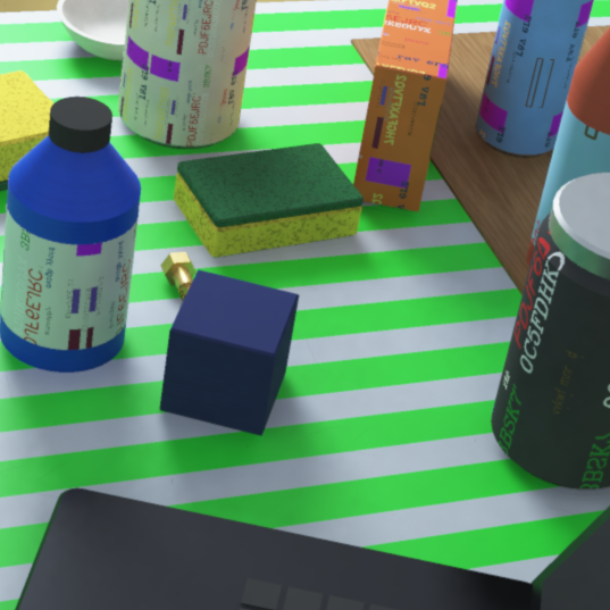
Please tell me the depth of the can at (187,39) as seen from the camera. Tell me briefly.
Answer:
Roughly 115.1 cm.
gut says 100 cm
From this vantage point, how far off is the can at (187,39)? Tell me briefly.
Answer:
Roughly 115.1 cm.
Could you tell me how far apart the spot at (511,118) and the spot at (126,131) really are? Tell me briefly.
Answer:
The distance is about 23.5 cm.
